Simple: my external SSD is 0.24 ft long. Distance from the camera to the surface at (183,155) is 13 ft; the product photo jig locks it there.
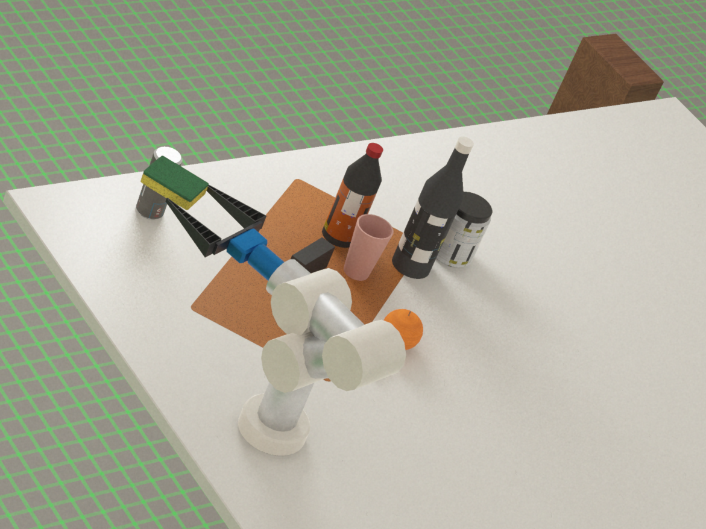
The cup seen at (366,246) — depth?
The camera is 9.4 ft from the cup seen at (366,246).

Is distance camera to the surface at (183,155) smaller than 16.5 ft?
yes

